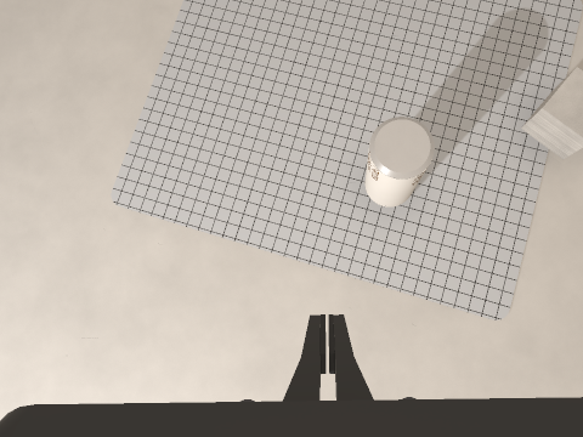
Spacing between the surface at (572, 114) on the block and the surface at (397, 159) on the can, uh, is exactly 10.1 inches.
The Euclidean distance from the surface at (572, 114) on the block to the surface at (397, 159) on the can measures 10.1 inches.
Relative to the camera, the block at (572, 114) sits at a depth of 20.2 inches.
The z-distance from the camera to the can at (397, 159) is 17.1 inches.
